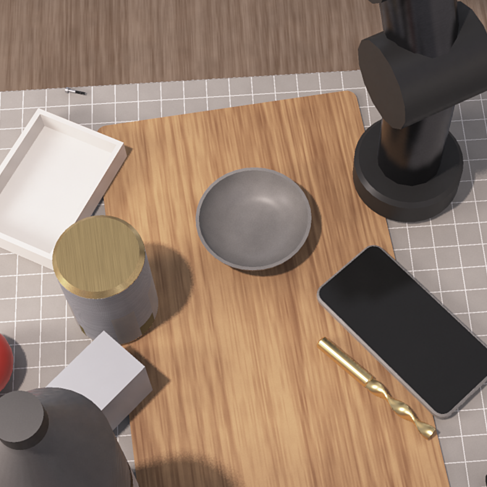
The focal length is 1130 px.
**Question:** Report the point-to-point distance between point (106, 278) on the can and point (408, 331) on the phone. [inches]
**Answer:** 10.5 inches.

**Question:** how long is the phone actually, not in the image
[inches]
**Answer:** 6.3 inches.

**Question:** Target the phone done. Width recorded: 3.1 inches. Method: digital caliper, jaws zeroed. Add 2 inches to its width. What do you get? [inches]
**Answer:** 5.1 inches.

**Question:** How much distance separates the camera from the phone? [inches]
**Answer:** 39.5 inches.

